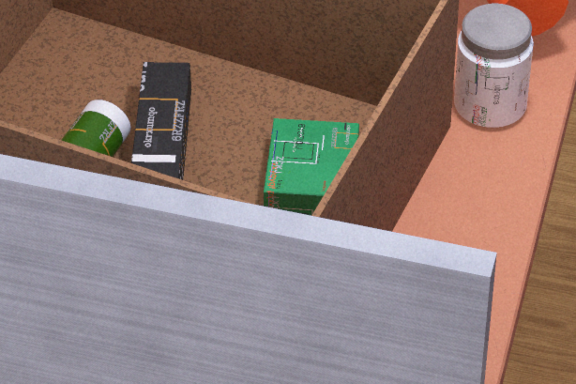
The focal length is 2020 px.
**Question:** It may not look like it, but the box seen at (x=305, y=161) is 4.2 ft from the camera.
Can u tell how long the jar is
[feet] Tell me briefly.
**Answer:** 0.3 ft end to end.

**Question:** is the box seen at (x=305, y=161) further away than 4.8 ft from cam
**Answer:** No

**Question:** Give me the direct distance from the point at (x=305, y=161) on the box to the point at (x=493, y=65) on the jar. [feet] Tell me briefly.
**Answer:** Straight line: 0.4 ft.

